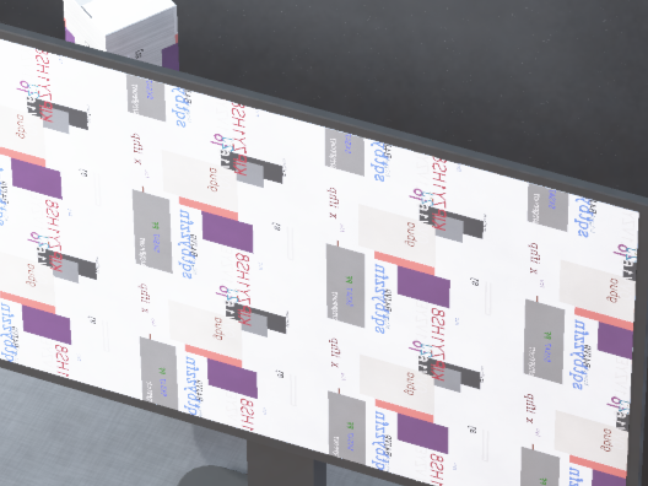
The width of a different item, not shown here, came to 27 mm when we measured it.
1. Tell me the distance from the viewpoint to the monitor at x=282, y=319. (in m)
3.64 m
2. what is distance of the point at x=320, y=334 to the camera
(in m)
3.63 m
